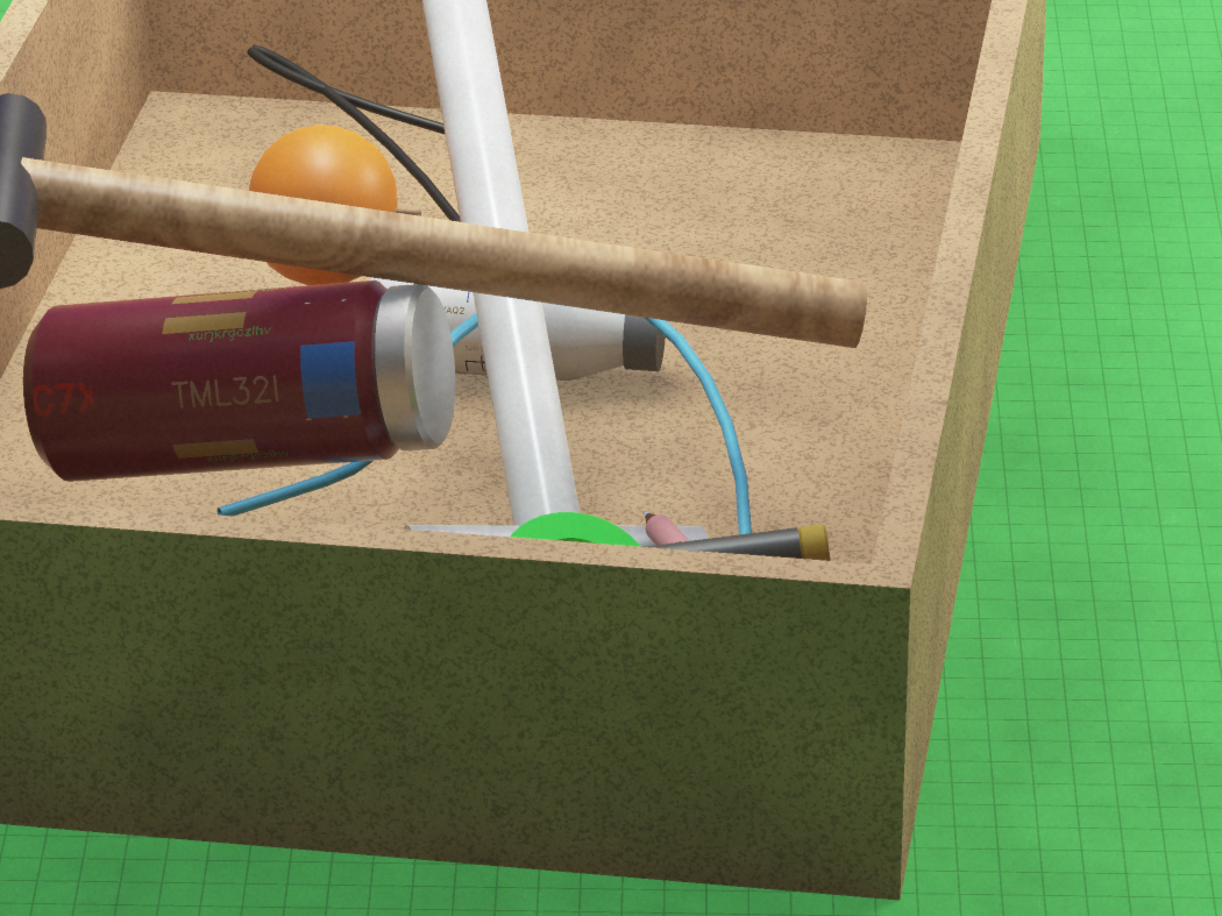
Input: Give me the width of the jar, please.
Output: 6 cm
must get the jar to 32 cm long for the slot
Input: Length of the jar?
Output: 16 cm
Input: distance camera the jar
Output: 198 cm
